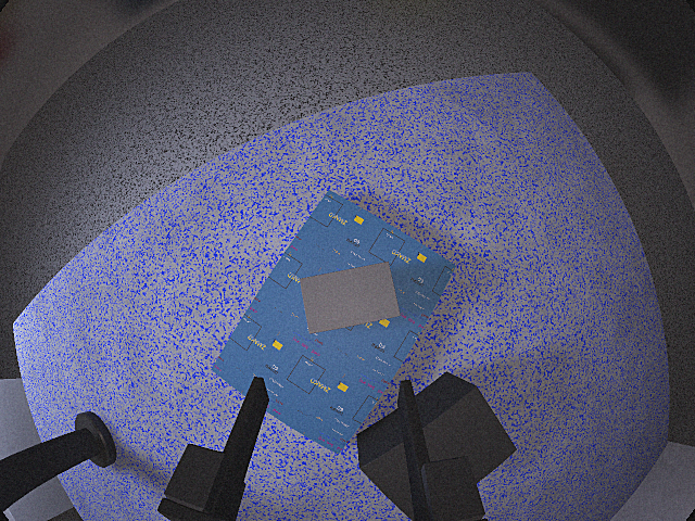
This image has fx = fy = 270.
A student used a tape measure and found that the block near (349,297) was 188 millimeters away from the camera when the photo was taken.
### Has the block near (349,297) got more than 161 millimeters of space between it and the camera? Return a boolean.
True

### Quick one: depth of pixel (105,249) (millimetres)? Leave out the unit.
248

